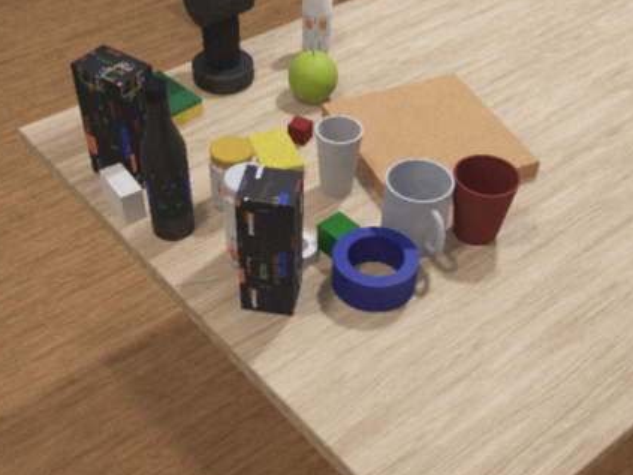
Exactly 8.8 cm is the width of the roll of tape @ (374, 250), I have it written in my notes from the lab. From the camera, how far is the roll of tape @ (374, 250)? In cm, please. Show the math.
True size = 8.8 cm (given)
Edge pixels: (333, 267), (417, 272)
Size in pixels = sqrt((417 - 333)^2 + (272 - 267)^2) = 84 px
Focal length ≈ 850 px
Distance from the camera = focal length * true size / size in pixels = 850 * 8.8 / 84 = 89.0 cm
